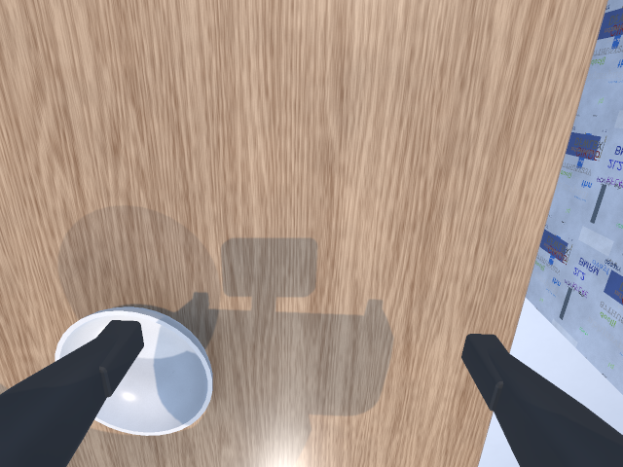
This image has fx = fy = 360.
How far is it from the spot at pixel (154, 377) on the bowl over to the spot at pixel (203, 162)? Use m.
Around 0.16 m.
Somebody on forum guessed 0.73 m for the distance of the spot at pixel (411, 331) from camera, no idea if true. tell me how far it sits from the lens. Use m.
Close to 0.24 m.
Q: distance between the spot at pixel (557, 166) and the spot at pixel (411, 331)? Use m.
approx 0.13 m
